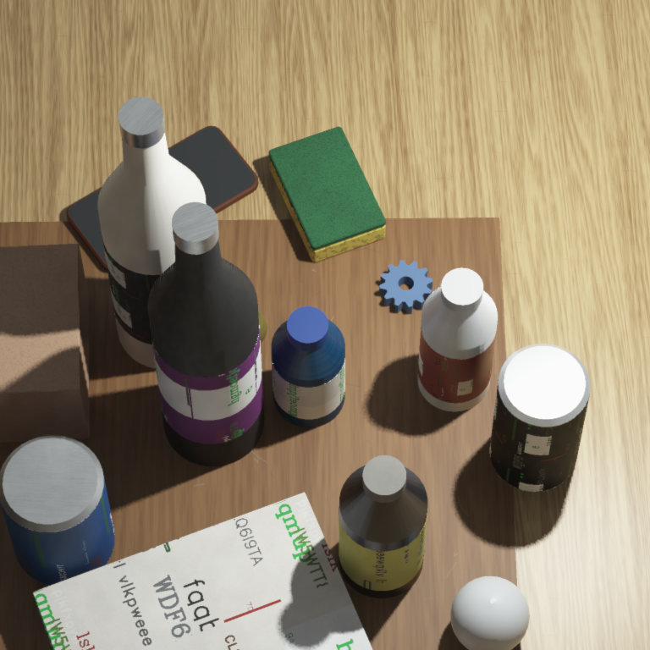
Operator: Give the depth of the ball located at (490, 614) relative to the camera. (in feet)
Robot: About 6 feet.
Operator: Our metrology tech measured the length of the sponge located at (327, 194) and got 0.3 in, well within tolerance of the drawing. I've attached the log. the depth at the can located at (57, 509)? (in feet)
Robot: About 5.9 feet.
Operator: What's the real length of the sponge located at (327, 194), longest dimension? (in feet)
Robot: 0.3 in can't be right. It looks like about 0.3 feet.
